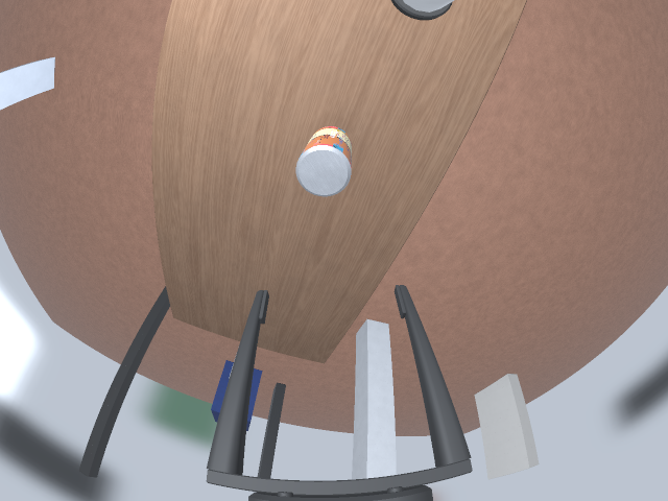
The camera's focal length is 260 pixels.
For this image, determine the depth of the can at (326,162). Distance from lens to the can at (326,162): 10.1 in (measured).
The camera is 10.1 in from the can at (326,162).
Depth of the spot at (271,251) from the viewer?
Depth: 18.7 in.
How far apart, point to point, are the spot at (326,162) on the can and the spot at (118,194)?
55.7 in
